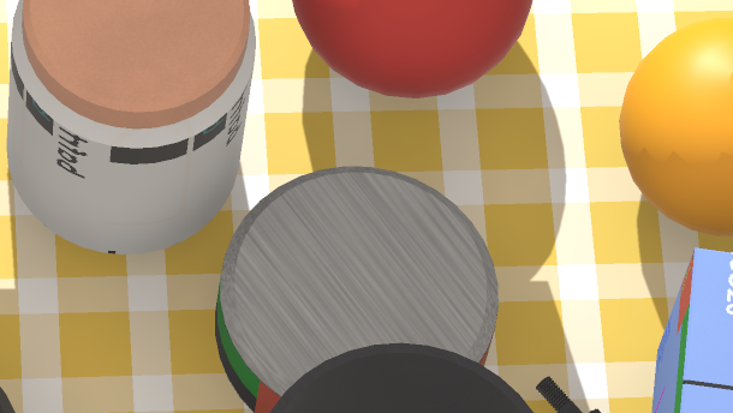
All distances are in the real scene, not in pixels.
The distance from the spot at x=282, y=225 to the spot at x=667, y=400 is 0.13 m.
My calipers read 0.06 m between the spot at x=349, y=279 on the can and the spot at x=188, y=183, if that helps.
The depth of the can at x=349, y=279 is 1.49 m.
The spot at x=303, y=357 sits 1.47 m from the camera.
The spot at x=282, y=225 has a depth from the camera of 1.49 m.
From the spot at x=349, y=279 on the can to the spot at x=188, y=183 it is 0.06 m.
